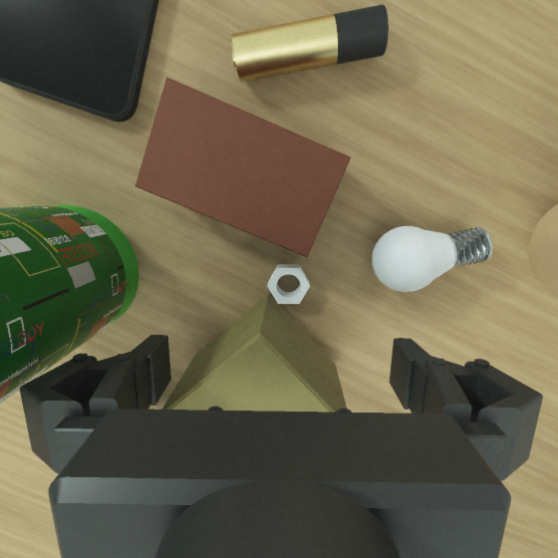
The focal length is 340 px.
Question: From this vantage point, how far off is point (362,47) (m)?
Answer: The distance between the lens and point (362,47) is 0.142 m.

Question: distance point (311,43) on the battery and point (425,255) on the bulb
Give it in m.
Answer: The segment joining point (311,43) on the battery and point (425,255) on the bulb has a length of 0.102 m.

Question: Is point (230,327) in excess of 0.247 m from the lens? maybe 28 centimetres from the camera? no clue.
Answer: no

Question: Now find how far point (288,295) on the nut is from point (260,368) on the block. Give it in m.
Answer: The vector from point (260,368) on the block to point (288,295) on the nut has a length of 0.055 m.

